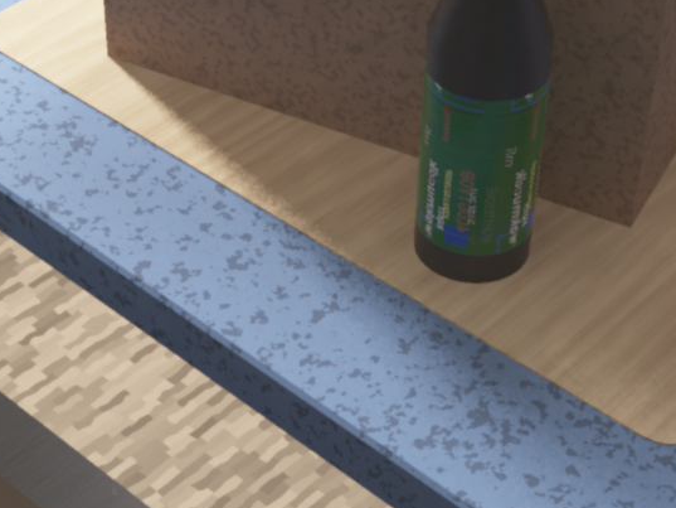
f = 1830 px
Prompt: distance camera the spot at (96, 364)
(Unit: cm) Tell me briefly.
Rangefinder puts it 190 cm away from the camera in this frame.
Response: 190 cm from the camera.

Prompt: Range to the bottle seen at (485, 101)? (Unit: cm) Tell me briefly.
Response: 67.1 cm.

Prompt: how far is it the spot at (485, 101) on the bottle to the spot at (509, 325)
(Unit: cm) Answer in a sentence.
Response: I get 9.4 cm.

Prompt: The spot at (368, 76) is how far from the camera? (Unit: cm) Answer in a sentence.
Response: It's 77.6 cm away.

